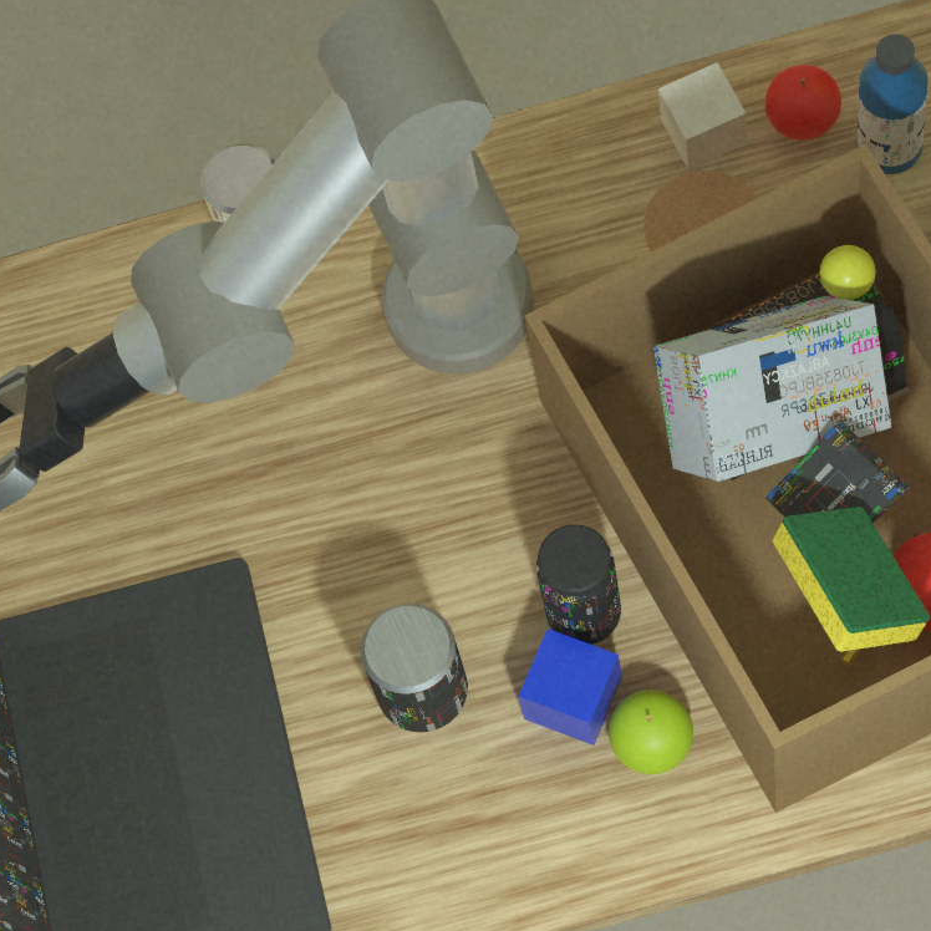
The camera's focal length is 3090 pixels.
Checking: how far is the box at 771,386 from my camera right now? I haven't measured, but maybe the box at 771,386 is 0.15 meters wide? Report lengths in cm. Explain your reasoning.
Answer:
True size ≈ 11.2 cm
Edge pixels: (753, 318), (794, 457)
Apparent size = √((794 − 753)² + (457 − 318)²) = 145 px
Depth = focal length × true size / apparent size = 3090 × 11.2 / 145 = 238.7 cm
